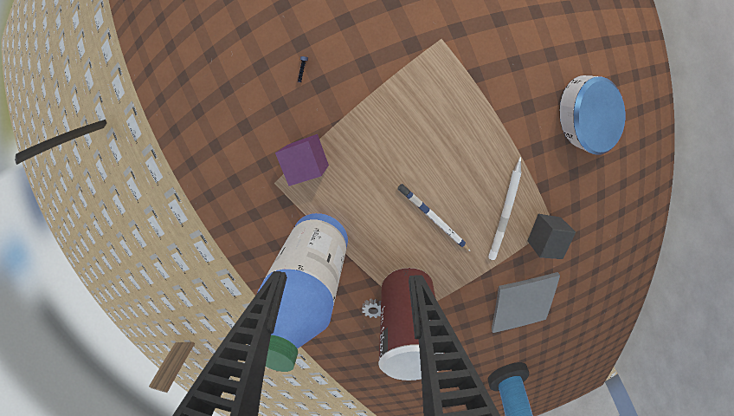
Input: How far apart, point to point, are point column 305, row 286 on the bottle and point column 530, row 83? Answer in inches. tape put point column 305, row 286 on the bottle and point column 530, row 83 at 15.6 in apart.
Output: 15.6
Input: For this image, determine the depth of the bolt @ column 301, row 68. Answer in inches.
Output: 12.5
